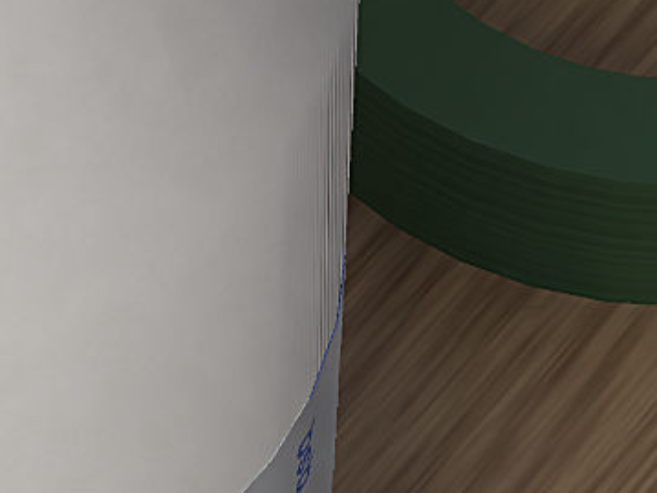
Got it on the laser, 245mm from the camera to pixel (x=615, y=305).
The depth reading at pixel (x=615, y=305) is 245mm.
